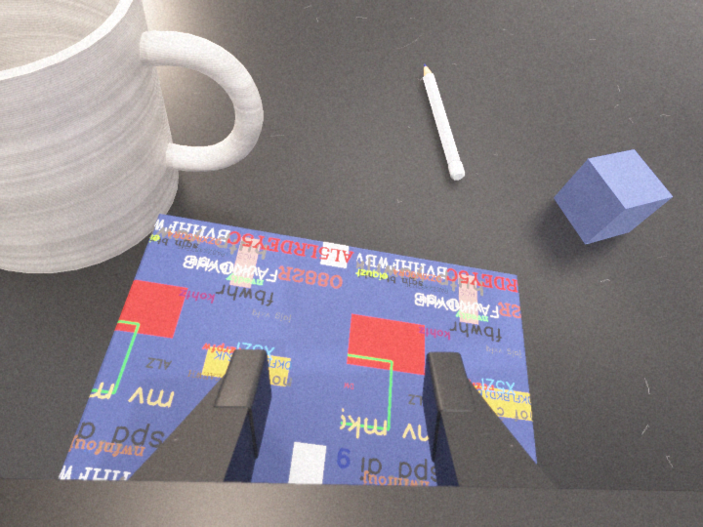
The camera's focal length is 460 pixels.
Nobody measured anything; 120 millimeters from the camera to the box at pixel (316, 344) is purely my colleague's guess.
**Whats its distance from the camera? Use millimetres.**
136

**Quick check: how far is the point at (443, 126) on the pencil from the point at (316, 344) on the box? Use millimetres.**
157

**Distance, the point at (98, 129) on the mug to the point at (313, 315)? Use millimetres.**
85

